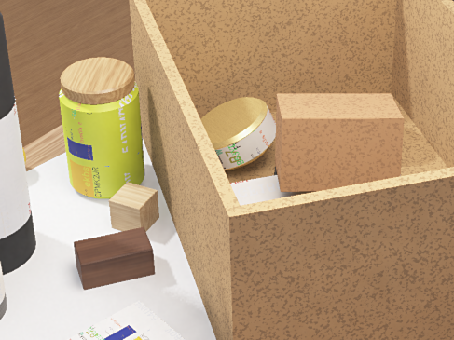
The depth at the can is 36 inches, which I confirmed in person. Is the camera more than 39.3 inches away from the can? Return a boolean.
false
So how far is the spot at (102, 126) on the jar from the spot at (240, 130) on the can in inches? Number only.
4.6
